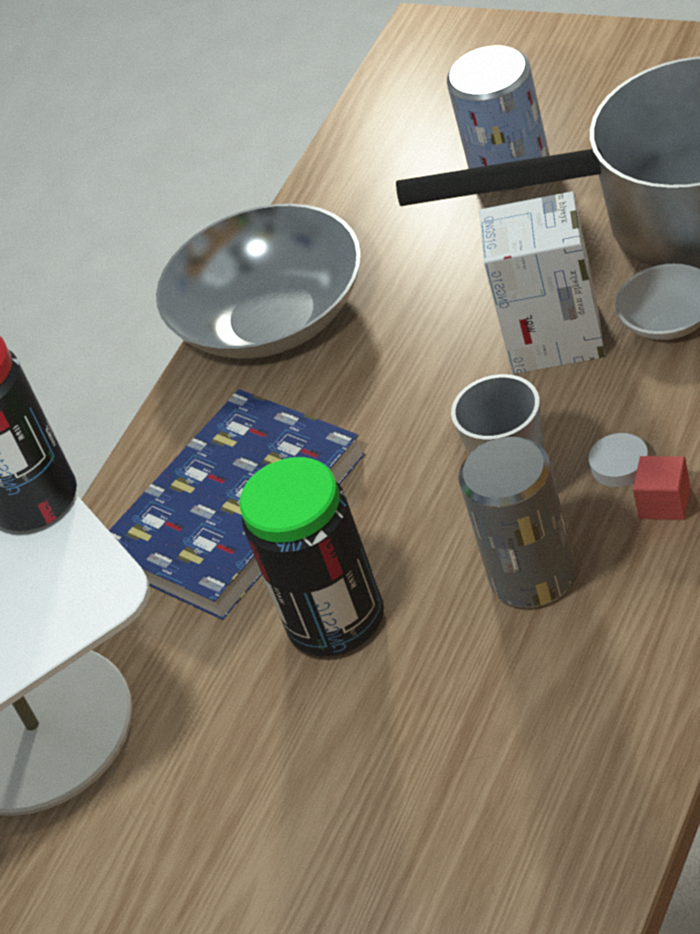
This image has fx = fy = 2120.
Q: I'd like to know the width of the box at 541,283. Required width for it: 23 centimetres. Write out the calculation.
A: Depth ≈ 166.3 cm
Edges: (492, 293), (590, 273)
Size in pixels = √((590 − 492)² + (293 − 273)²) = 100 px
Real size = depth × size in pixels ÷ focal length = 166.3 × 100 ÷ 2120 = 7.8 cm
